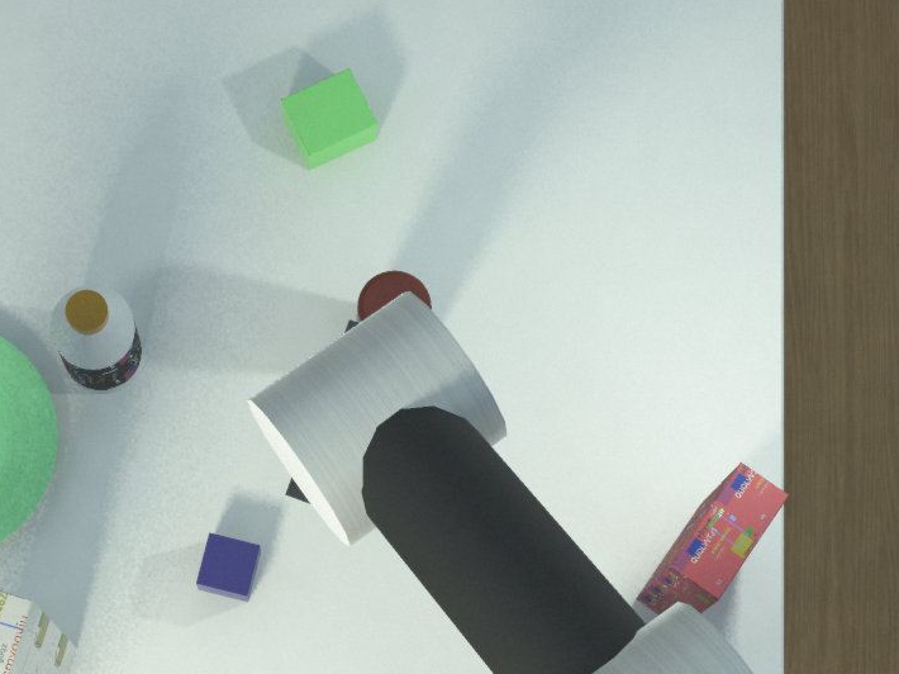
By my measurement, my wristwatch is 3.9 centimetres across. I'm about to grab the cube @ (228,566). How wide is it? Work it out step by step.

Depth ≈ 185.8 cm
Opposite edges: (201, 560), (254, 573)
Span in pixels = √((254 − 201)² + (573 − 560)²) = 55 px
Focal length ≈ 2530 px
Physical span = depth × span in pixels / focal length = 185.8 × 55 / 2530 = 4.0 cm
